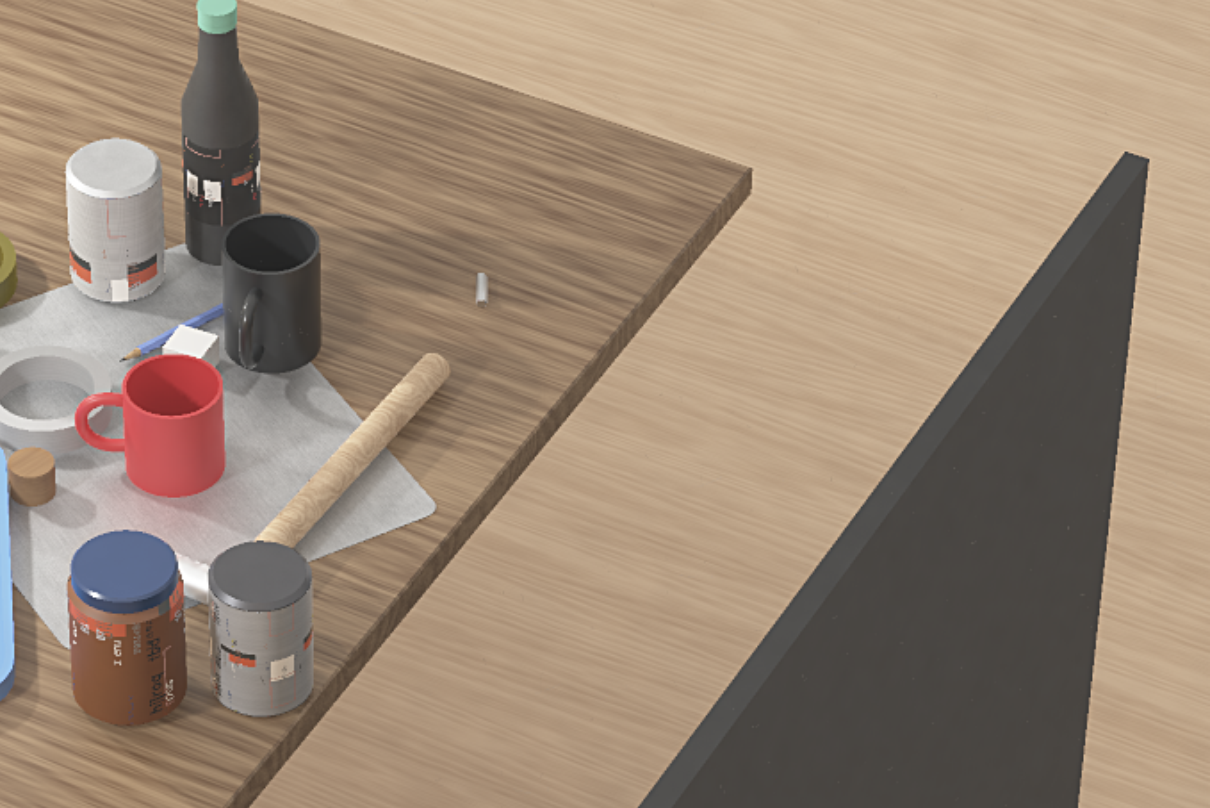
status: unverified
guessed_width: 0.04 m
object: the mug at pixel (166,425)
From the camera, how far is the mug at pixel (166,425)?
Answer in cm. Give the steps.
Physical size ≈ 11.4 cm
Edge pixels: (75, 425), (223, 425)
Apparent size = 223 − 75 = 148 px
Focal length ≈ 5540 px
Depth = focal length × physical size ÷ apparent size = 5540 × 11.4 ÷ 148 = 426.7 cm
